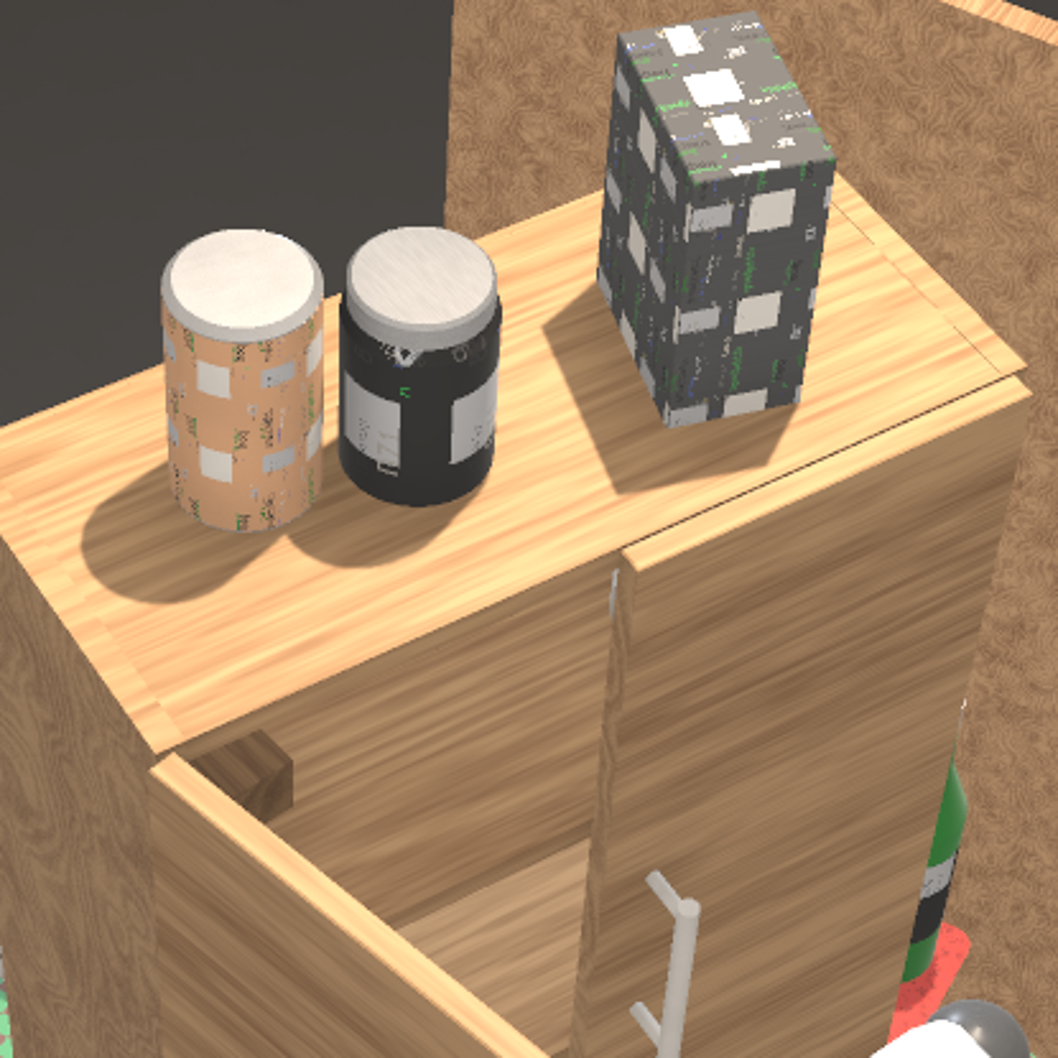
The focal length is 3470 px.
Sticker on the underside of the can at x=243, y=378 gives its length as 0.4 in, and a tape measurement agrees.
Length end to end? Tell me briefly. I think there's been a mix-up: it looks like 0.4 ft, not 0.4 in.
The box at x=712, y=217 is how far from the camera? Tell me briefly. Depth: 4.7 ft.
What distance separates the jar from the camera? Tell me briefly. Looks like 4.7 ft.
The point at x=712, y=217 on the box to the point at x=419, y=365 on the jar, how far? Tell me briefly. It comes to 0.5 ft.
